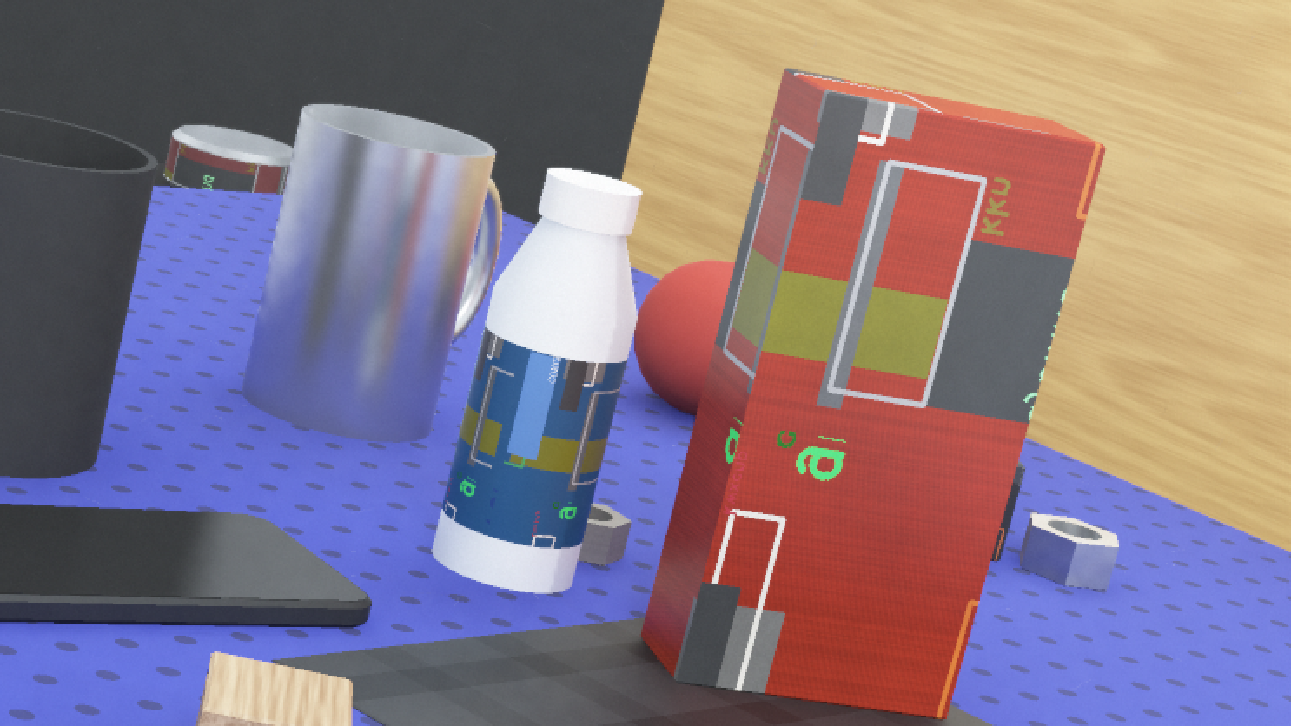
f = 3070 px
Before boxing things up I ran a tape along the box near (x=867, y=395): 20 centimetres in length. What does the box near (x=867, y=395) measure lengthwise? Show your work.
Physical span ≈ 20.0 cm (your figure)
Answer: 20.0 cm
